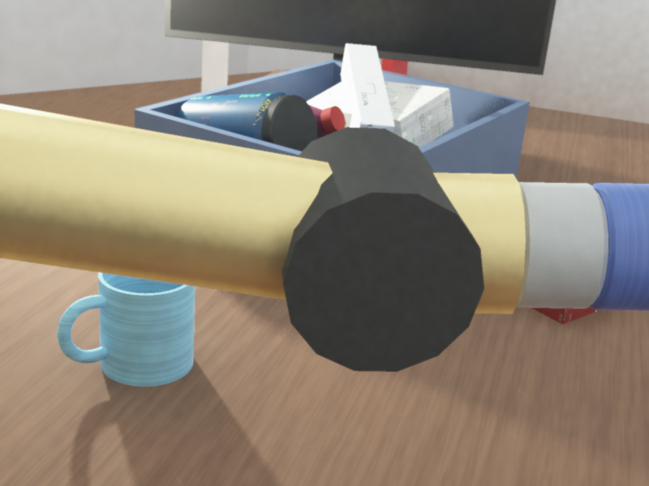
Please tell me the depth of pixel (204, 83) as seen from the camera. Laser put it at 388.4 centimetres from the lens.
388.4 centimetres
